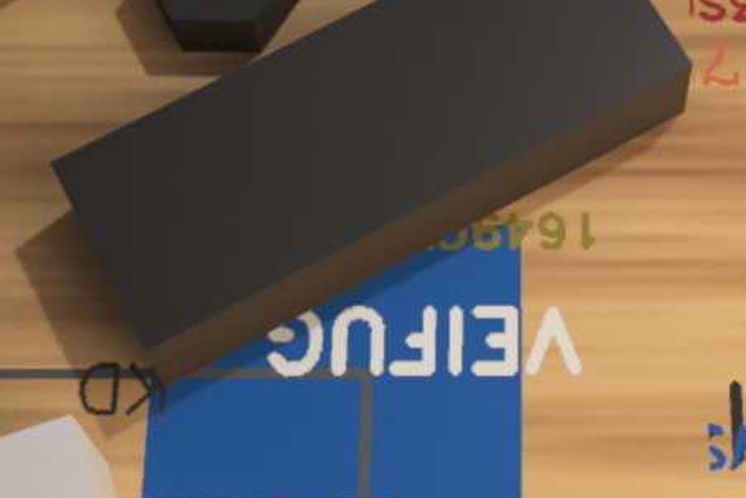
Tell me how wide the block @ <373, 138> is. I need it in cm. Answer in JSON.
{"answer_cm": 4.2}

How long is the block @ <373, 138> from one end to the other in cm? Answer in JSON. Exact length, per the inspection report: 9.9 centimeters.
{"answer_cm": 9.9}

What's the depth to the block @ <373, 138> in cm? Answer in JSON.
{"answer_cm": 32.8}

